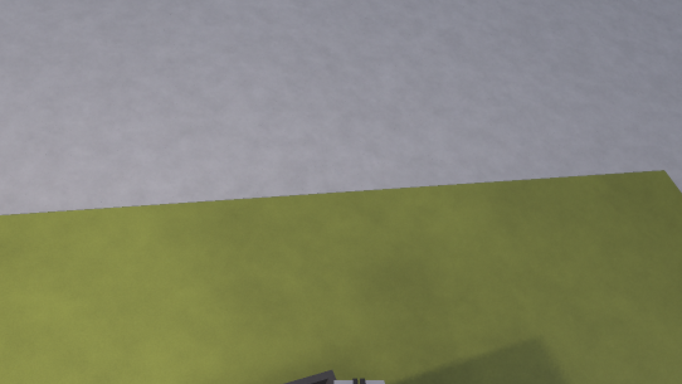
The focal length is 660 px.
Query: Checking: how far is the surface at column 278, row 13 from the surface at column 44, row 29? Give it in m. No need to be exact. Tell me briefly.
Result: Close to 0.7 m.
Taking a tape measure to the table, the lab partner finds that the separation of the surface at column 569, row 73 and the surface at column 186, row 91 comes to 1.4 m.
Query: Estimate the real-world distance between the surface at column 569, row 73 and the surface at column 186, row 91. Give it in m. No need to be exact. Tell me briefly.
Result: 1.4 m
